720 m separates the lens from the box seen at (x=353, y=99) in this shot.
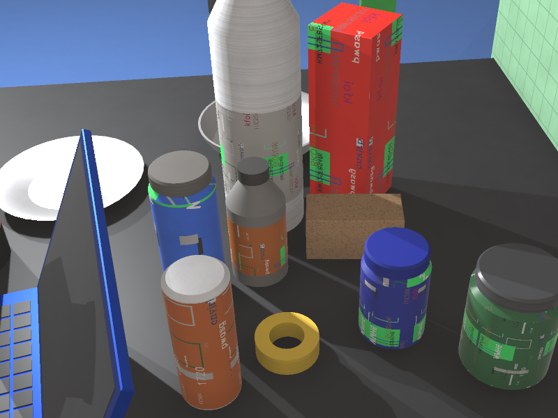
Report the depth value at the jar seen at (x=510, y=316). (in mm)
roughly 549 mm
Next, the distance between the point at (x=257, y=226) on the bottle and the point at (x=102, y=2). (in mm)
roughly 3179 mm
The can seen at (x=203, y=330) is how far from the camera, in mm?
roughly 535 mm
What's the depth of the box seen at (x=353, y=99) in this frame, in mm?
720 m can't be right. It looks like about 721 mm.
